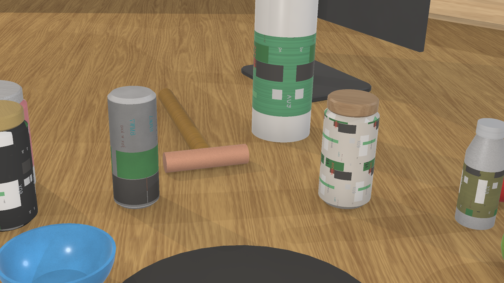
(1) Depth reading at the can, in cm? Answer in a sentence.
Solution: It's roughly 70.4 centimetres from the lens.
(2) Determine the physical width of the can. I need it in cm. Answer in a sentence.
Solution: It measures about 5.1 centimetres.
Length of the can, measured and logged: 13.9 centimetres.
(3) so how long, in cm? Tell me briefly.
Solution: 13.9 centimetres end to end.
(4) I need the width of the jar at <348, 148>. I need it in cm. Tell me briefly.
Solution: 6 centimetres
